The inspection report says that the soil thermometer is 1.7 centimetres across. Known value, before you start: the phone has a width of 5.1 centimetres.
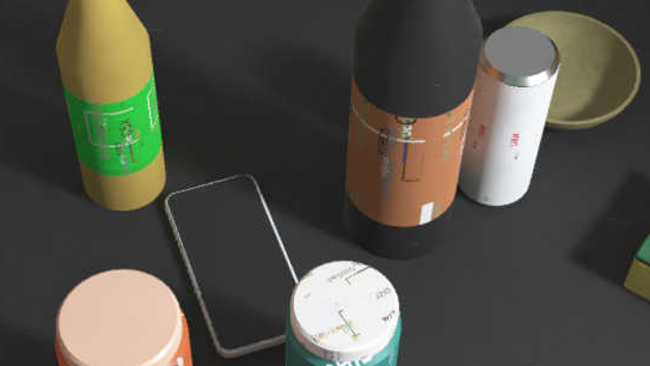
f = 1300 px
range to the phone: 66.7 centimetres
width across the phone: 5.1 centimetres
